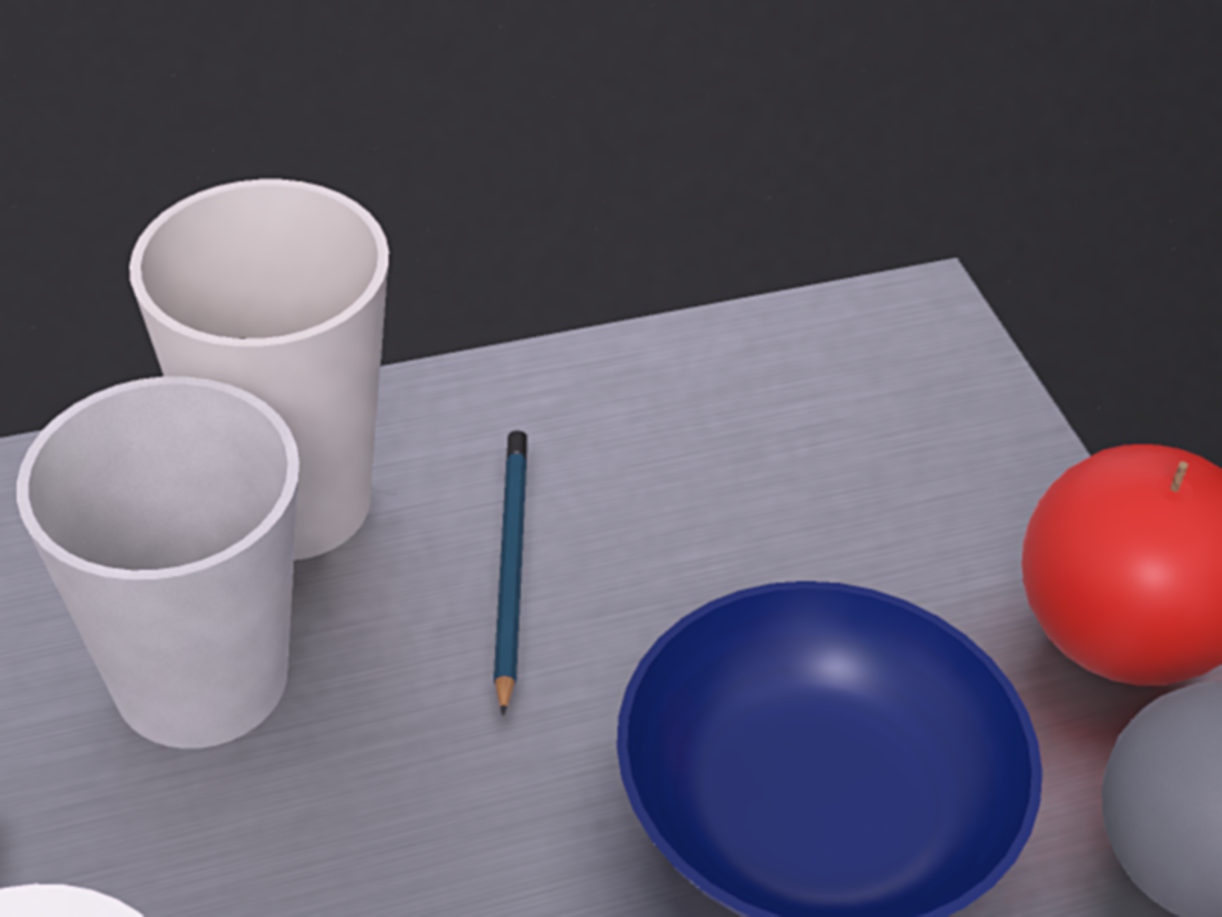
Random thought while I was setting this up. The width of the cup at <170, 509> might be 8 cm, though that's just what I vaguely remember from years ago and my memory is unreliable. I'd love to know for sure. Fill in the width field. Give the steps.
Depth ≈ 49.6 cm
Edge pixels: (71, 613), (295, 501)
Apparent span = √((295 - 71)² + (613 - 501)²) = 250 px
Focal length ≈ 1850 px
Real span = depth · apparent span / focal length = 49.6 · 250 / 1850 = 6.7 cm
